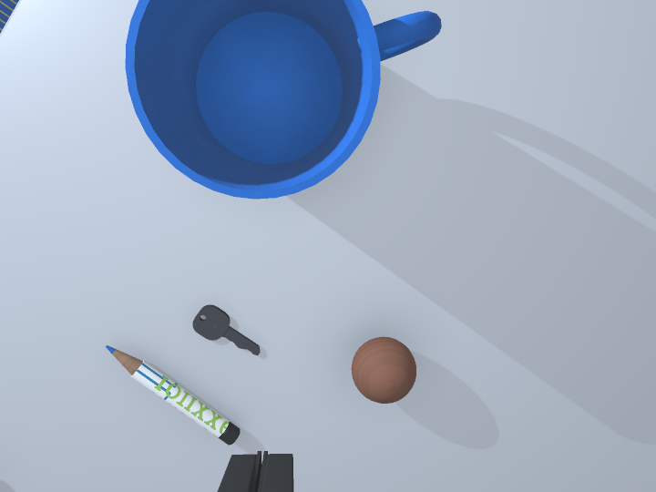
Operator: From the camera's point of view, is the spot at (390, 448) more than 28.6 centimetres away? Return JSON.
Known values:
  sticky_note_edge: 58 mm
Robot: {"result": true}
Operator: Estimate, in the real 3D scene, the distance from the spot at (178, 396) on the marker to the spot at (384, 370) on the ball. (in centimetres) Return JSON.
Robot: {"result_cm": 13}
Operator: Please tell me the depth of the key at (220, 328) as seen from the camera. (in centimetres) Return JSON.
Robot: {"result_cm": 31.2}
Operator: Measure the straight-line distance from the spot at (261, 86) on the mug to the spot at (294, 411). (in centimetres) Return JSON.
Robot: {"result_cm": 20.7}
